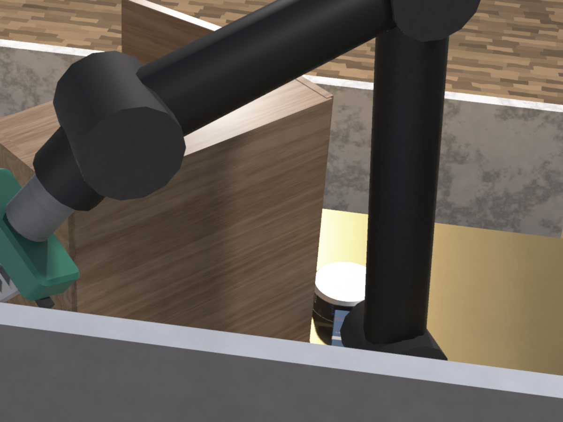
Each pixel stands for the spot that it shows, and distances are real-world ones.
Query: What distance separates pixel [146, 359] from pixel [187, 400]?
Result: 38 mm
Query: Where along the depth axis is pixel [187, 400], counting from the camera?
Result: 828 mm
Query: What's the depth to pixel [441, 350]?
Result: 1384 mm
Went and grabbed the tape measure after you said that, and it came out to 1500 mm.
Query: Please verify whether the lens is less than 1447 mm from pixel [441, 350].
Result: no
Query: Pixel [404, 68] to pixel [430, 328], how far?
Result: 554 mm
